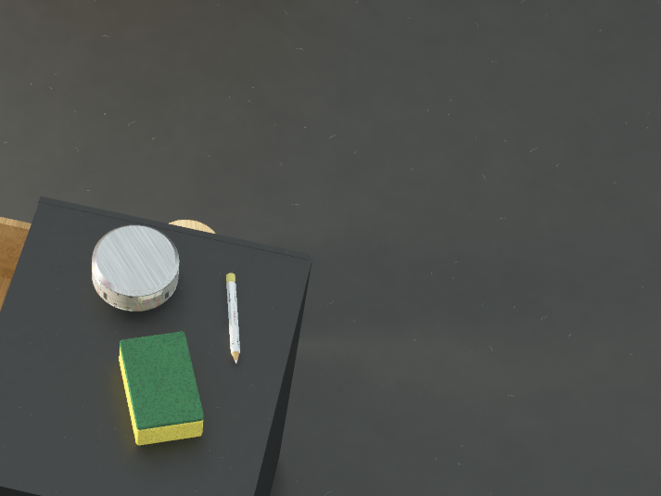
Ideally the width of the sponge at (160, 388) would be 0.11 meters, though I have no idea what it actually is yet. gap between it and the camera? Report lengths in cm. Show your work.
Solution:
Physical size ~ 6.6 cm
Opposite edges: (126, 395), (195, 381)
Apparent size = sqrt((195 - 126)**2 + (395 - 381)**2) = 70 px
Focal length ~ 1800 px
Depth = focal length * physical size / apparent size = 1800 * 6.6 / 70 = 169.7 cm
